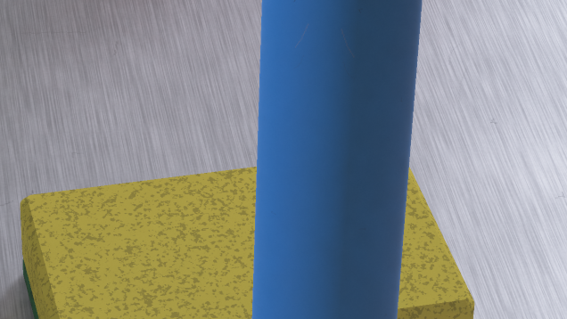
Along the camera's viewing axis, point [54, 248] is 60.6 centimetres out.
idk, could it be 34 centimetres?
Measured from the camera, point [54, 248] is 60.6 centimetres away.
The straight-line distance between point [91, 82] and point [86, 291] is 13 centimetres.
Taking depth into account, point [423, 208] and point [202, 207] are 5.7 centimetres apart.
